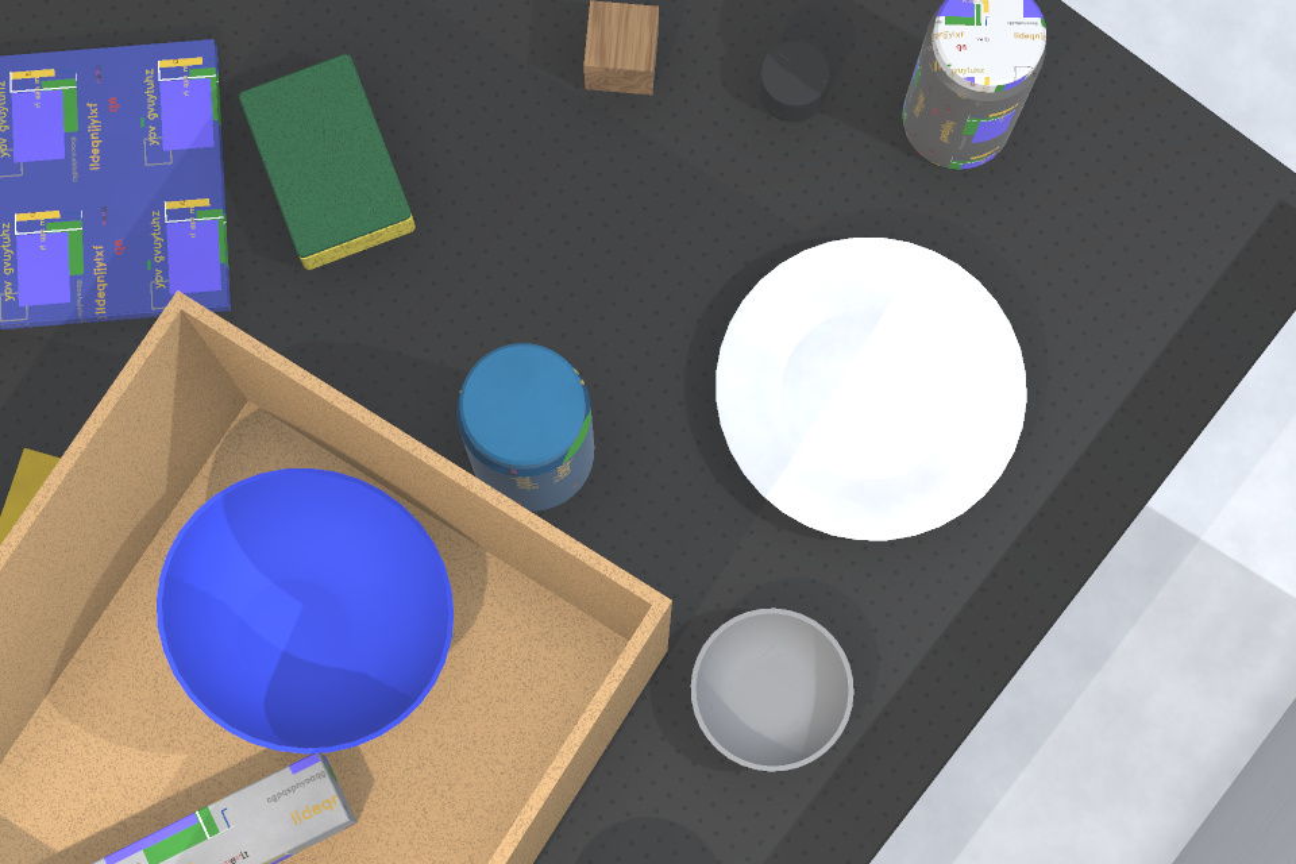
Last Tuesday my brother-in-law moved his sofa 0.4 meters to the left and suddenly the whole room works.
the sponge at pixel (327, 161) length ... 0.1 meters.
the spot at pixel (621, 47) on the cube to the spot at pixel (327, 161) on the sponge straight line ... 0.2 meters.
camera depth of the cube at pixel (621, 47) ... 1.5 meters.
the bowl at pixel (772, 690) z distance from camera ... 1.4 meters.
